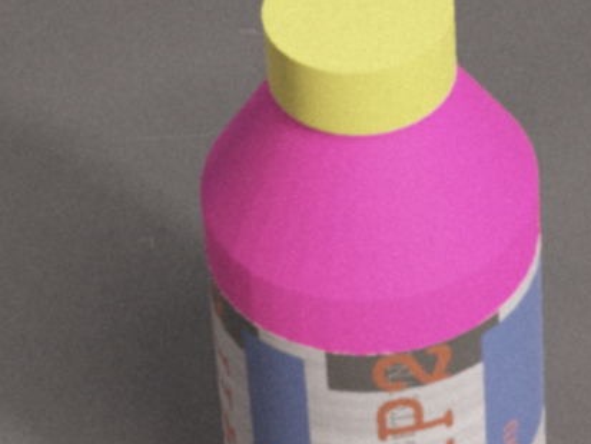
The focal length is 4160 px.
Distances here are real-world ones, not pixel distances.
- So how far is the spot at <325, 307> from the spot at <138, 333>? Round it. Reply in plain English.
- The distance is about 12 cm.
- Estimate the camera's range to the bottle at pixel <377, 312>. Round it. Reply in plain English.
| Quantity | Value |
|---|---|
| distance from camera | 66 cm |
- Using the given value, 66 cm.
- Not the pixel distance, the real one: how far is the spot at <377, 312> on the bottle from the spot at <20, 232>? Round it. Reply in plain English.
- I get 15 cm.
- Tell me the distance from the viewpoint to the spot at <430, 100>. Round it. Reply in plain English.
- That's 65 cm.
